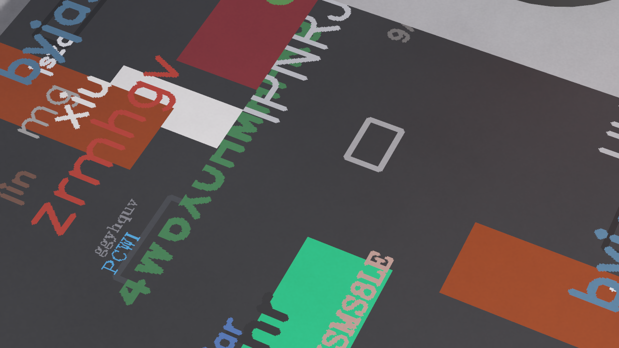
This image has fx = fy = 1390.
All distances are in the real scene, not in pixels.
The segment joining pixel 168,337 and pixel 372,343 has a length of 0.051 metres.
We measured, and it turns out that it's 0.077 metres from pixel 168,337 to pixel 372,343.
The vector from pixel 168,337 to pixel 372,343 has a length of 0.077 metres.
